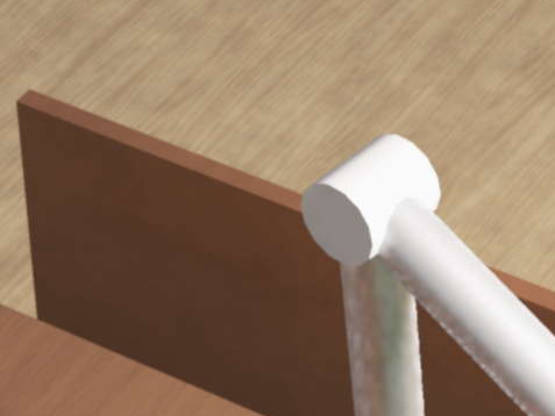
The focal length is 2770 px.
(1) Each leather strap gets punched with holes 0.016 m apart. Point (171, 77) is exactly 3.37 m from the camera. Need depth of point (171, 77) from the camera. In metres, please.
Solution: 3.37 m
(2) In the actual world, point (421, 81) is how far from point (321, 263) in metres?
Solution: 1.27 m
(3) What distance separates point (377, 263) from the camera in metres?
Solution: 1.66 m
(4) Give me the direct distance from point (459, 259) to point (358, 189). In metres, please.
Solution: 0.07 m
